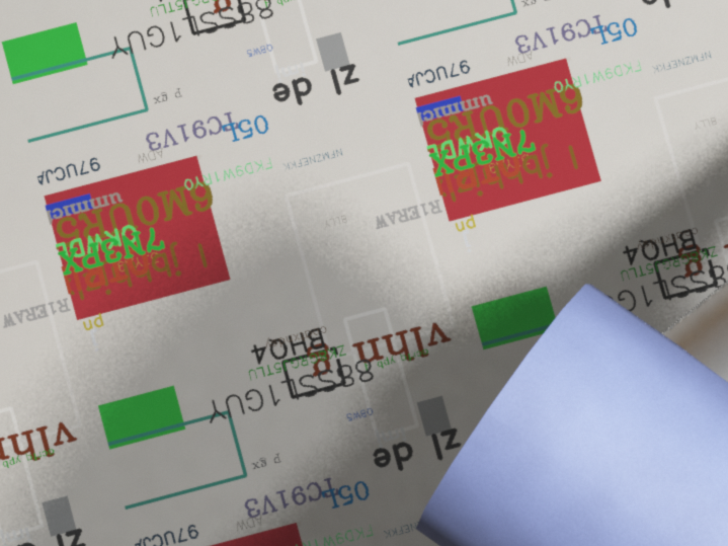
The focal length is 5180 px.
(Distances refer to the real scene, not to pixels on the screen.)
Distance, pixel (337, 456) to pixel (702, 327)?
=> 1.5 ft
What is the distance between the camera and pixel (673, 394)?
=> 5.4 ft
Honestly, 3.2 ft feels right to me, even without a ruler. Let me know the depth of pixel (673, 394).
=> 5.4 ft
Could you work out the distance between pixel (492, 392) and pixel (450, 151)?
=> 0.3 ft
